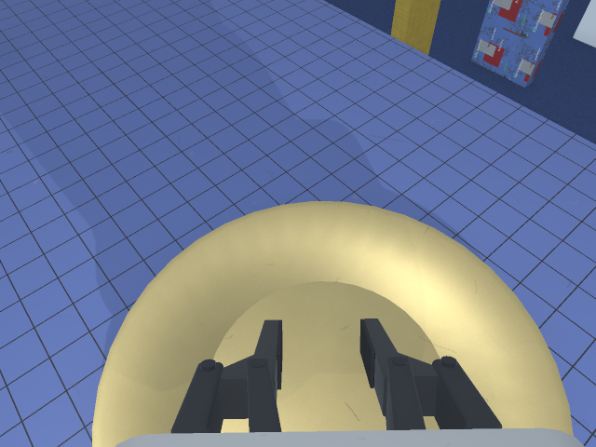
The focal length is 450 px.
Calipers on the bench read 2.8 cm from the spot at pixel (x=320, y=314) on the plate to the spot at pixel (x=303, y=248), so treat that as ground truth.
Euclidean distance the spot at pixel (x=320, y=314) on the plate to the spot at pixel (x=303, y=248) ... 2.8 cm.
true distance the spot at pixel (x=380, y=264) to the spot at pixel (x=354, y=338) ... 3.2 cm.
